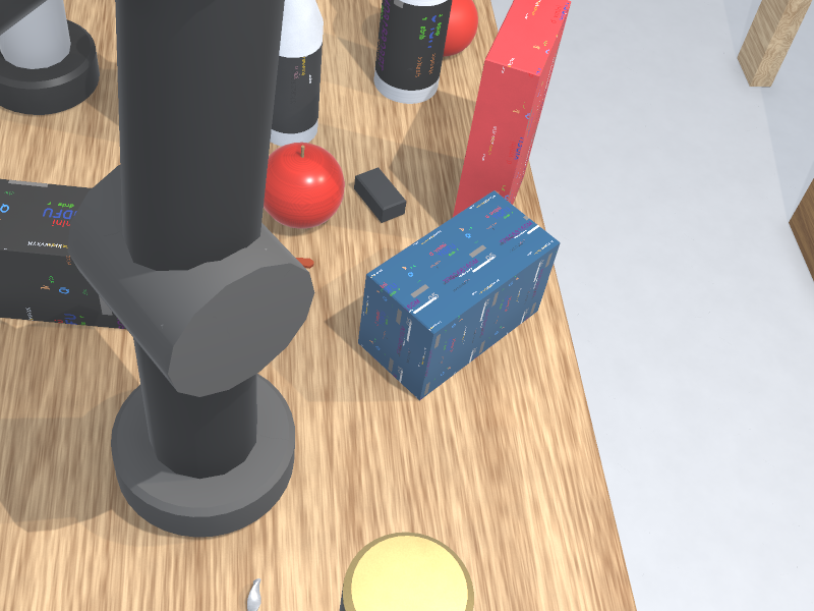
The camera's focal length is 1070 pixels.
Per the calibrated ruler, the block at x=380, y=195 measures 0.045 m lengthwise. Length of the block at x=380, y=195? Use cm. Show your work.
Real size ≈ 4.5 cm, as given
No estimate is needed, so the answer is 4.5 cm.
